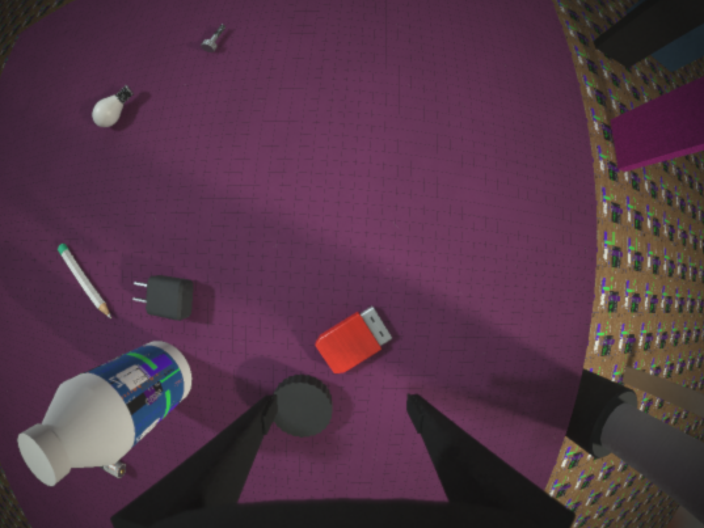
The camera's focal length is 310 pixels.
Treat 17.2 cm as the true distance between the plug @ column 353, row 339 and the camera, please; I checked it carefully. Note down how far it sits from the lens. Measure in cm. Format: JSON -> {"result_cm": 17.2}
